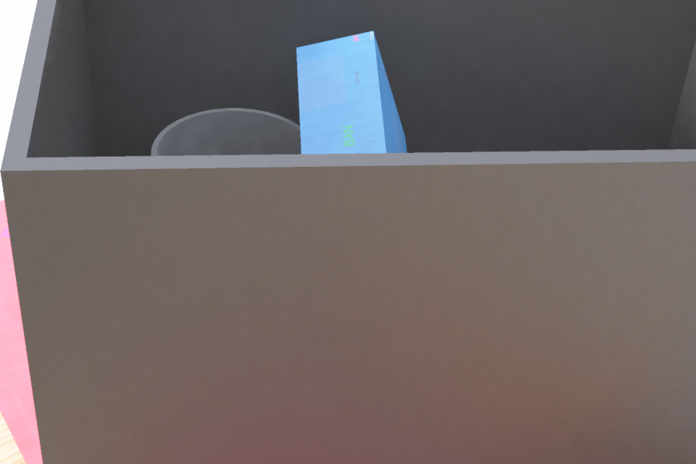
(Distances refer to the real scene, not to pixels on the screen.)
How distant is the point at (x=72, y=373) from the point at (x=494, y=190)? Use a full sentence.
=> Taking depth into account, the point at (x=494, y=190) and the point at (x=72, y=373) are 19 cm apart.
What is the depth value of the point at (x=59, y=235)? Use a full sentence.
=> The point at (x=59, y=235) has a depth from the camera of 45.1 cm.
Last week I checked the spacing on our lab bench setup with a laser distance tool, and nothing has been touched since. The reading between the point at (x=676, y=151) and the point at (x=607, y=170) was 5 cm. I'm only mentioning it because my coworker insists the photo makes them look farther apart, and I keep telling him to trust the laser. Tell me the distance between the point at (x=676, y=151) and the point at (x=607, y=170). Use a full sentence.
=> Going straight from the point at (x=676, y=151) to the point at (x=607, y=170) covers 5 cm.
